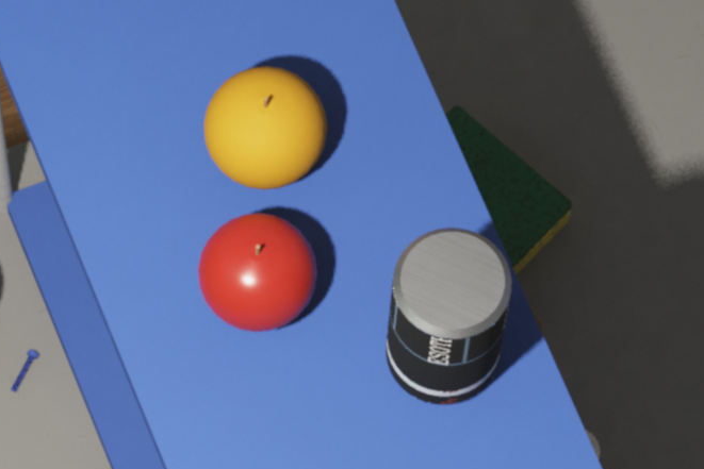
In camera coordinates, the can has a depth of 7.6 feet.
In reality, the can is 0.2 feet wide.
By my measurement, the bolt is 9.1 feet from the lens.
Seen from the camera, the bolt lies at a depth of 9.1 feet.
